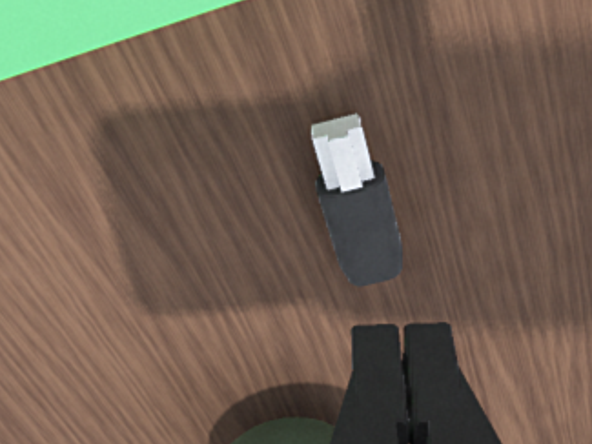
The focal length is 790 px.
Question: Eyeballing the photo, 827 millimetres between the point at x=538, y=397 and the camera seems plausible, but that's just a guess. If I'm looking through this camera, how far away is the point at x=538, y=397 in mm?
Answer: 256 millimetres

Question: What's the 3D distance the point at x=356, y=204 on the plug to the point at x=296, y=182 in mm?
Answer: 18 millimetres

